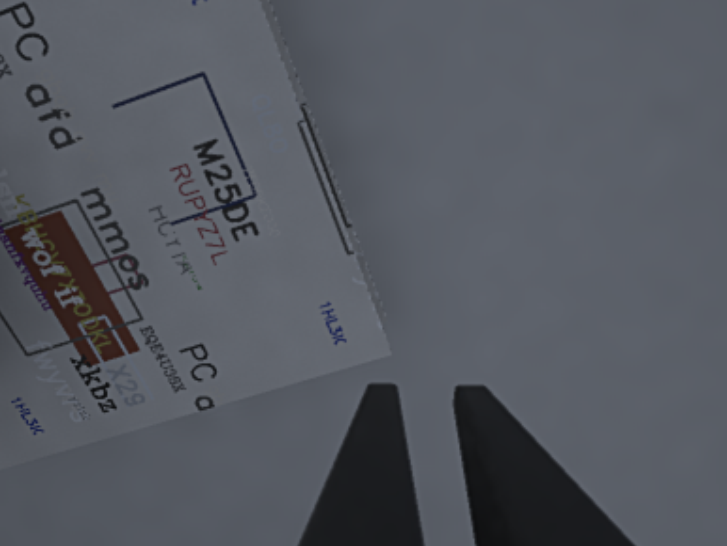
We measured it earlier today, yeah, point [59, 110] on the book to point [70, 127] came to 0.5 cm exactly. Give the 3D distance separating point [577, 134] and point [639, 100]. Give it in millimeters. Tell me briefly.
It comes to 20 millimeters.
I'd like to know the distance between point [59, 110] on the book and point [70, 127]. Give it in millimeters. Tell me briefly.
5 millimeters, as you mentioned.
